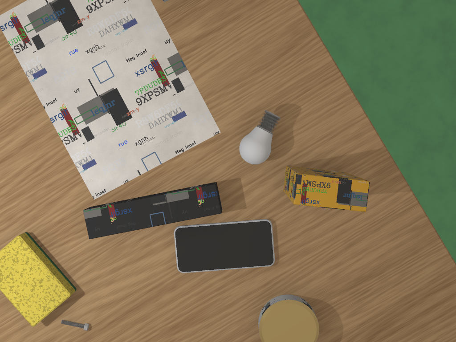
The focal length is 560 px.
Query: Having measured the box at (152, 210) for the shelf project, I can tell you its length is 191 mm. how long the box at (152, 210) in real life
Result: 191 mm
